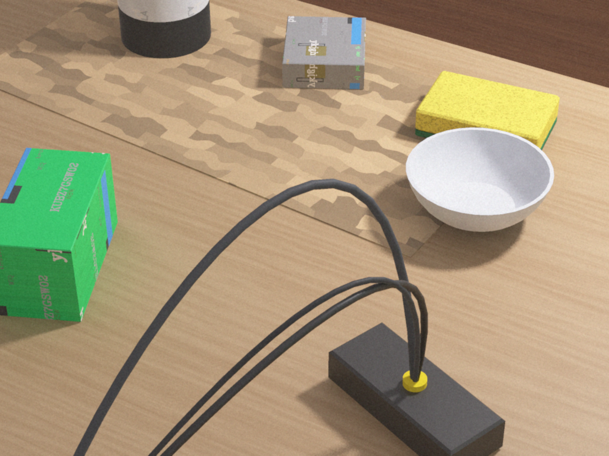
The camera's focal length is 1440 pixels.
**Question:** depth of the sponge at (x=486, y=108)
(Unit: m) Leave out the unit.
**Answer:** 1.255

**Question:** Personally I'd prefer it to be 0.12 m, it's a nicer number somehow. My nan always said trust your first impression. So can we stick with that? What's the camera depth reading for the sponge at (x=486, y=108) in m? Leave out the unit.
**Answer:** 1.255

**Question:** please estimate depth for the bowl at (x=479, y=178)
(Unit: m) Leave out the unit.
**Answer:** 1.21

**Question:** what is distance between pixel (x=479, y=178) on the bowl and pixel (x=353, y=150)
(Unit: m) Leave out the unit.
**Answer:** 0.116

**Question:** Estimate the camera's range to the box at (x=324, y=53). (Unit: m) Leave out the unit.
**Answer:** 1.328

